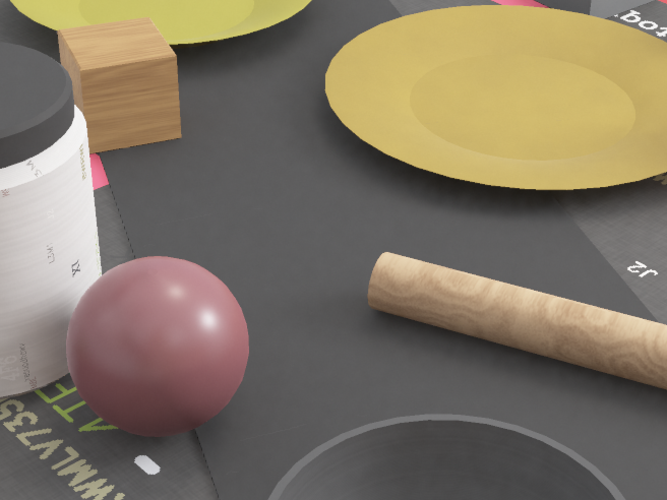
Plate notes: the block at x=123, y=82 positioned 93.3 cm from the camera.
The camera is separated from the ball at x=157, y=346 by 65.8 cm.
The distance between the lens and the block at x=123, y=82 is 93.3 cm.
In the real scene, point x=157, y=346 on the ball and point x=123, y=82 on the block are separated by 32.2 cm, point to point.
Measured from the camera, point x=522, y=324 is 75.3 cm away.
